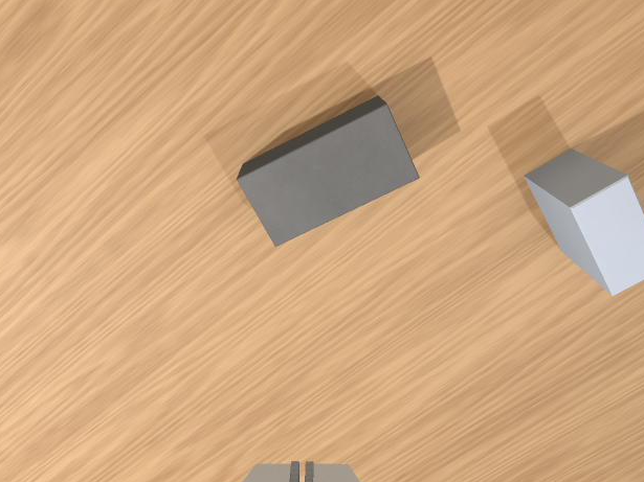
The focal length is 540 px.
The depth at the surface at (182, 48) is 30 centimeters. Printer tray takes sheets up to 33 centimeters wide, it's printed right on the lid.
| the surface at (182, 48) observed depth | 30 centimeters |
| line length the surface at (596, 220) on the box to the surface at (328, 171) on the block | 14 centimeters |
